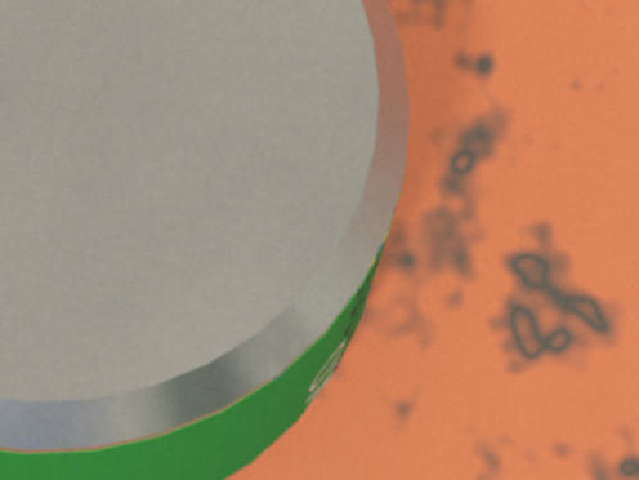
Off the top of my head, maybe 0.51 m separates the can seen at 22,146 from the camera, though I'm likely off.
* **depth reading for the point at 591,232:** 0.639 m
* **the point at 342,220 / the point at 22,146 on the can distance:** 0.036 m
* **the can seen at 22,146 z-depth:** 0.596 m
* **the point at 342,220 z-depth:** 0.597 m
